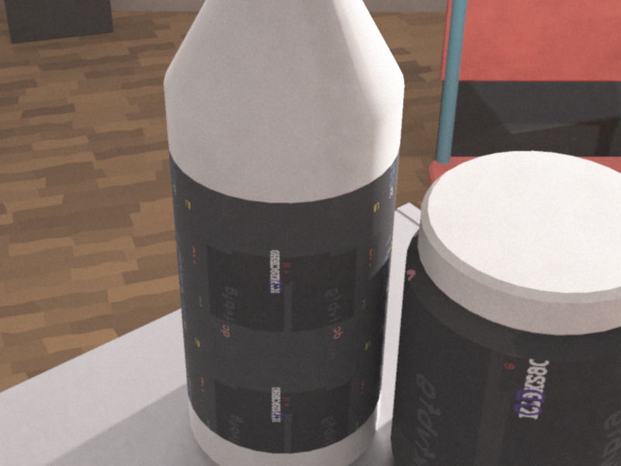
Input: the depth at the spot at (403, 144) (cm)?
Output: about 306 cm
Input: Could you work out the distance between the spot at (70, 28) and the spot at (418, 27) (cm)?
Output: about 118.1 cm
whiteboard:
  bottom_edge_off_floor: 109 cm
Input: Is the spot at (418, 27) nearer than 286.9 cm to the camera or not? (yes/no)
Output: no
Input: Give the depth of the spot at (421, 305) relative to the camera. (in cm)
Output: about 30.6 cm
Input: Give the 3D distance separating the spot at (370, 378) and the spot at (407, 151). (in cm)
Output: about 270.8 cm
